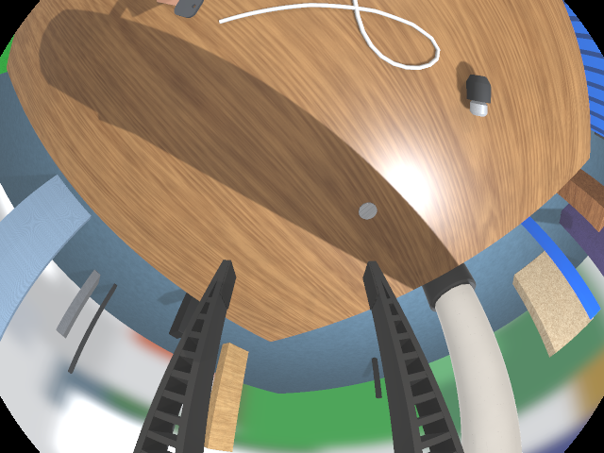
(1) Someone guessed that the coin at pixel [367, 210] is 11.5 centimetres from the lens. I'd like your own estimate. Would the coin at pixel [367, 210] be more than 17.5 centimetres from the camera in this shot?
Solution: Yes
